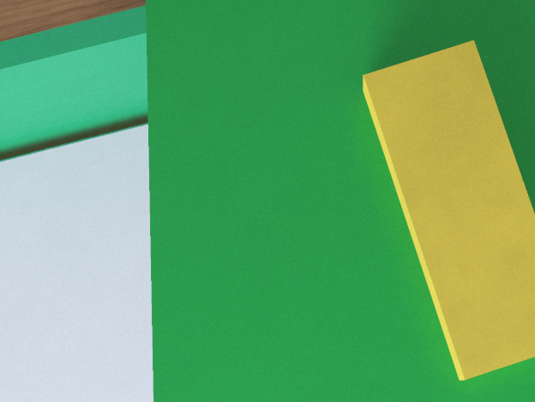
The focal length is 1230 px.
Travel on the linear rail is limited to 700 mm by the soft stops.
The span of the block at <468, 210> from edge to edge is 55 mm.
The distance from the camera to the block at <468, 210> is 550 mm.
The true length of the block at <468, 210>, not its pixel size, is 144 mm.
